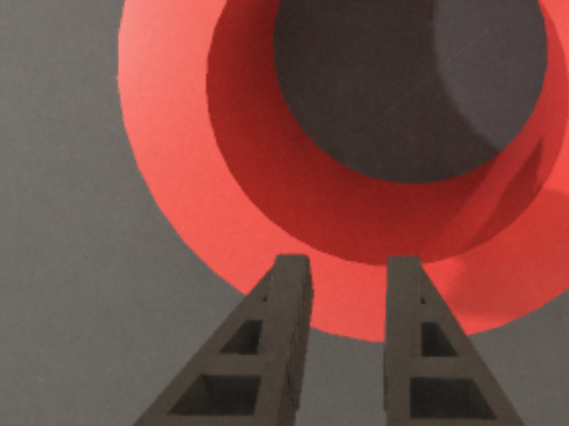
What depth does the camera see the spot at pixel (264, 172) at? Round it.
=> 17 cm
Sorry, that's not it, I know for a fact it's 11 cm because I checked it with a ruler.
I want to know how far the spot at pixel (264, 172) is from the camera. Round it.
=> 11 cm
